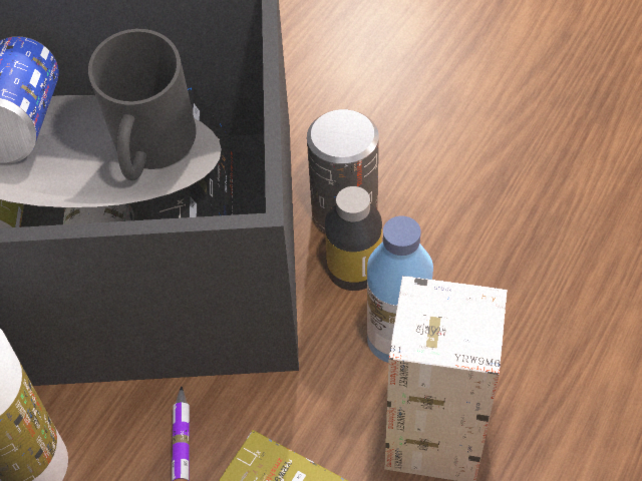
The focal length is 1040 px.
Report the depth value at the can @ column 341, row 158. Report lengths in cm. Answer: It's about 93 cm away.
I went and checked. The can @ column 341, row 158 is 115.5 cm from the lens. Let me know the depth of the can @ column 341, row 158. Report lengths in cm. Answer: 115.5 cm.
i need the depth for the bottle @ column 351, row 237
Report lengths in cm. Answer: 115.2 cm from the camera.
